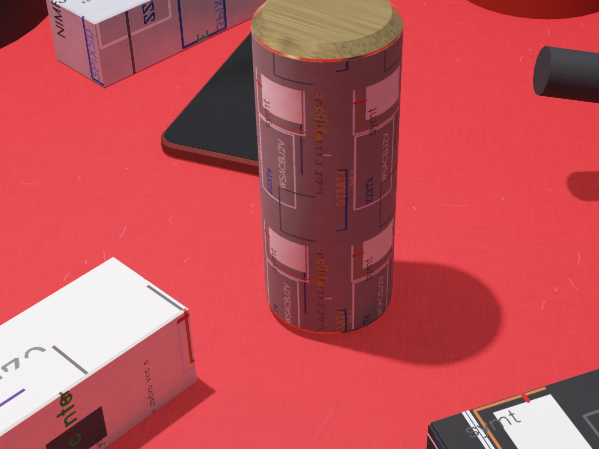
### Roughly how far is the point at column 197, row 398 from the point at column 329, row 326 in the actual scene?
6cm

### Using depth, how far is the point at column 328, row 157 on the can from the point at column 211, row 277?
11.1cm

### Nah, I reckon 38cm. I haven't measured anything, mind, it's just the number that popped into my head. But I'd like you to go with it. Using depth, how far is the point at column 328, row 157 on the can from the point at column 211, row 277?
11.1cm

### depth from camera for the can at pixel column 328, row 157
38.4cm

